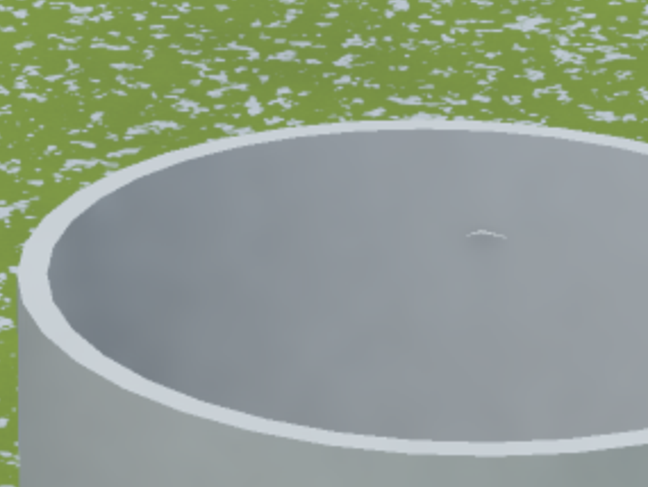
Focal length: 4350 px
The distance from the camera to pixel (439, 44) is 760mm.
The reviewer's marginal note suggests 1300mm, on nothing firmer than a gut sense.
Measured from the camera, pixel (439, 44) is 760mm away.
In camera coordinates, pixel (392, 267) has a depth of 489mm.
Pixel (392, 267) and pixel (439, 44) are 274mm apart.
